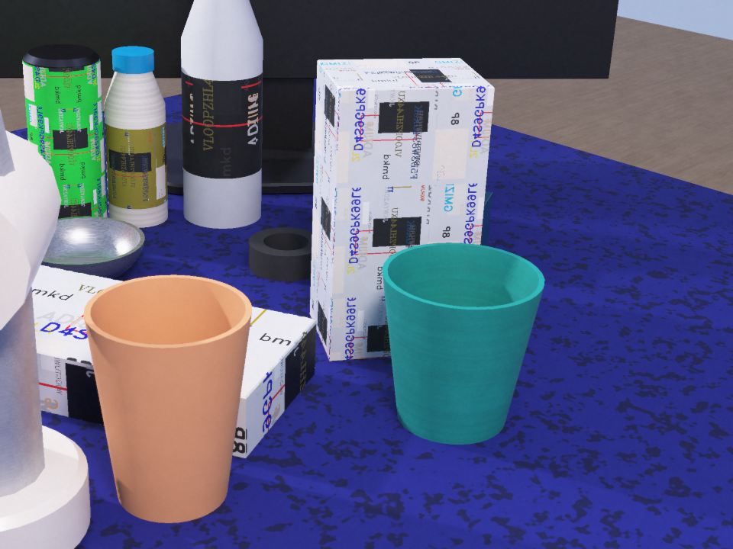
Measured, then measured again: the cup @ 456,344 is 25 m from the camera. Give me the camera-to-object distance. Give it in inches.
That 25 m doesn't fit this picture. I'd estimate 24.7 inches.

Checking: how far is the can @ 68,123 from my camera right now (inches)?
33.6 inches

